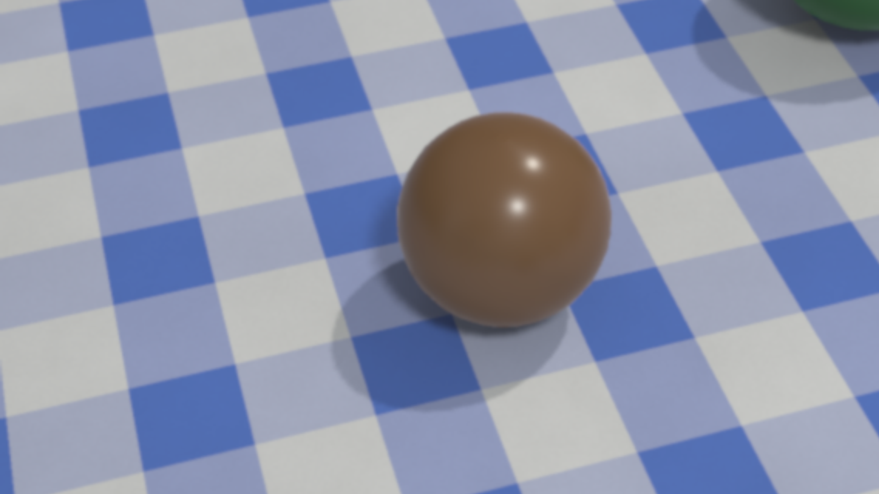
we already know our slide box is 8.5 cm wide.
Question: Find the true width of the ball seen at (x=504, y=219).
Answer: 3.8 cm

